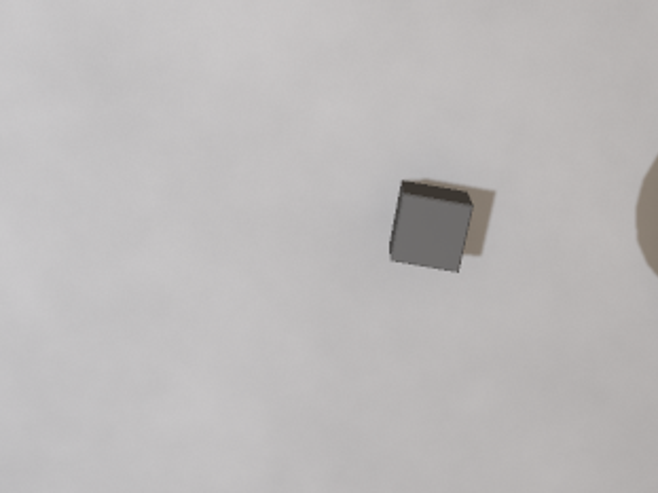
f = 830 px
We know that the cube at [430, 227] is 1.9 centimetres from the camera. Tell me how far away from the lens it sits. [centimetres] About 28.1 centimetres, going by the photo. Is 1.9 centimetres a typo?
